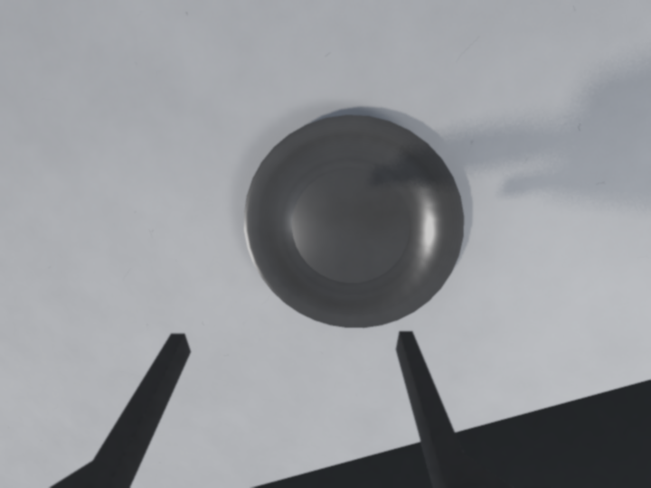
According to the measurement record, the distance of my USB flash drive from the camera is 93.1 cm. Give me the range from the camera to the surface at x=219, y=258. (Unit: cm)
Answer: 25.1 centimeters or so.
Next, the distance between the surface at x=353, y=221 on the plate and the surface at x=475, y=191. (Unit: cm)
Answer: The distance is about 8.5 centimeters.
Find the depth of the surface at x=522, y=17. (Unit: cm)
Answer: Approximately 16.9 centimeters.
